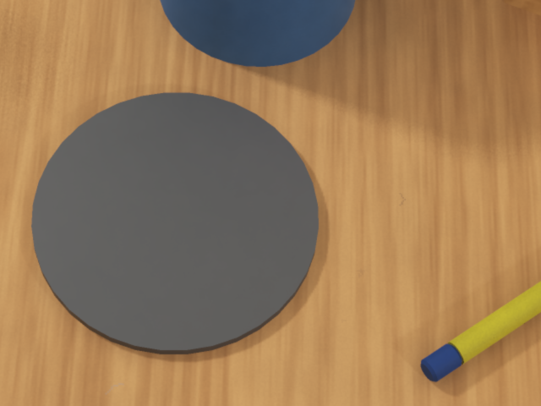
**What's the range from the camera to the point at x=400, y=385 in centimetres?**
47.2cm

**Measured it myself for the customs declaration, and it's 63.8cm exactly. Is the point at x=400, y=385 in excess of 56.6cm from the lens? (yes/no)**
yes

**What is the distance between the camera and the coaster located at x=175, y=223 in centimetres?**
66.3cm

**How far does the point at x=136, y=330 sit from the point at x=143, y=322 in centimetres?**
0.5cm

